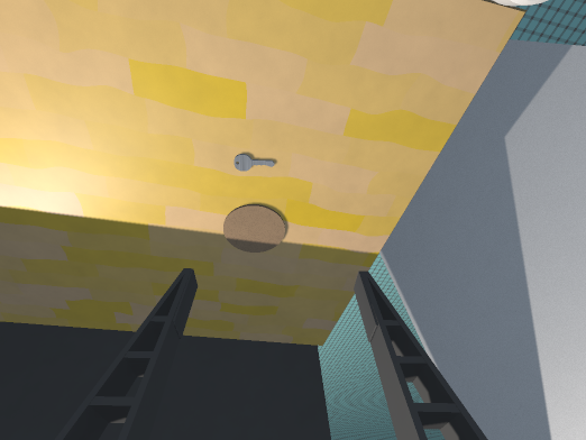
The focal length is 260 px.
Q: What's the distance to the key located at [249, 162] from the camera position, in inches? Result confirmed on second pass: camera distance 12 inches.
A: 12
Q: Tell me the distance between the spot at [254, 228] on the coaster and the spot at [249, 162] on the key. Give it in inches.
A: 4.1
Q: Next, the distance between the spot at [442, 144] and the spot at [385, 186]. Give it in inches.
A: 3.1
